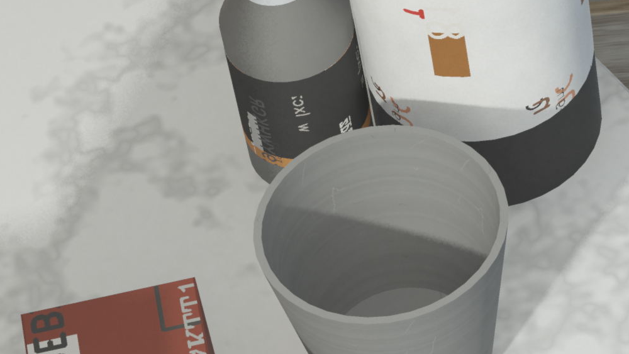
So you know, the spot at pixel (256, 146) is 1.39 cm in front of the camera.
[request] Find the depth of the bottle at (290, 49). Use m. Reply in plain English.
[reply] That's 1.34 m.
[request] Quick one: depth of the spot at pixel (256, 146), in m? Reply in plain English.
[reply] I think there's been a mix-up: it looks like 1.39 m, not 1.39 cm.
